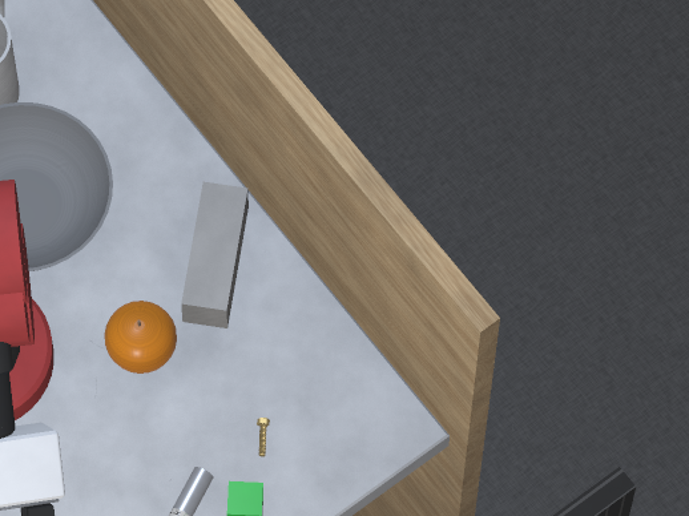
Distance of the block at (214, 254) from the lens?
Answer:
about 3.35 m
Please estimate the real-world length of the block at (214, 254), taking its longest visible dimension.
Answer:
about 0.12 m
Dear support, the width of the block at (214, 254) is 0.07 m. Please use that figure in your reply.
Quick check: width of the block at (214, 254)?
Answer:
0.07 m
